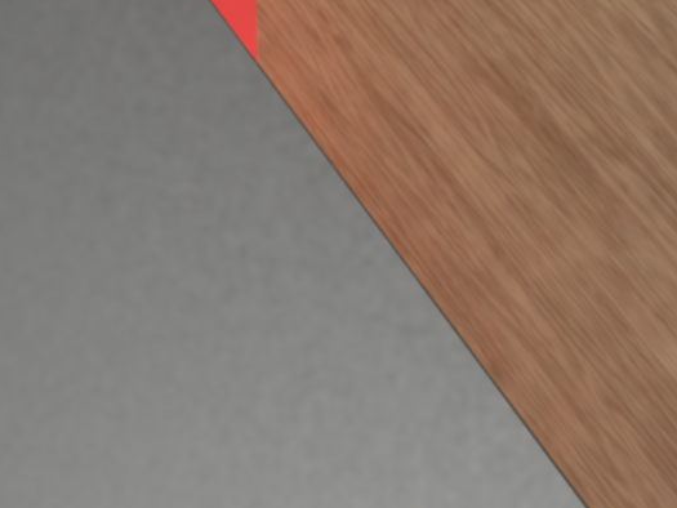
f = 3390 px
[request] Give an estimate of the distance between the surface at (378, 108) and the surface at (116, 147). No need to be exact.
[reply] That's roughly 69 cm.
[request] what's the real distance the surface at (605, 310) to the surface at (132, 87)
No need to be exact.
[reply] Just about 48 cm.
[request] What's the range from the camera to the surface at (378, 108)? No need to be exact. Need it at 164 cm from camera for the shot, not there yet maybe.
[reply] Somewhere near 157 cm.
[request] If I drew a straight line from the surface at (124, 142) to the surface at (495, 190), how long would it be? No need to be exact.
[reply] approx 57 cm
